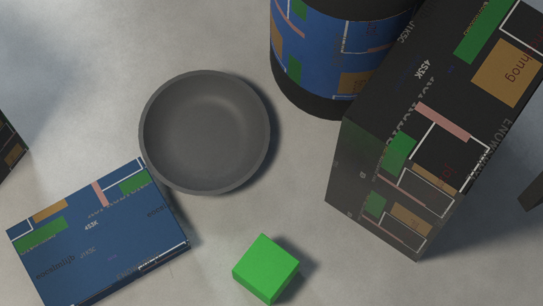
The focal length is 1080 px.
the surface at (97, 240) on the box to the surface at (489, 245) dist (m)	0.233
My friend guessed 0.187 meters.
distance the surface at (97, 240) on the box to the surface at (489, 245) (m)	0.233
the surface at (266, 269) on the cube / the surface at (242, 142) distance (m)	0.088
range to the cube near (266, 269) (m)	0.616
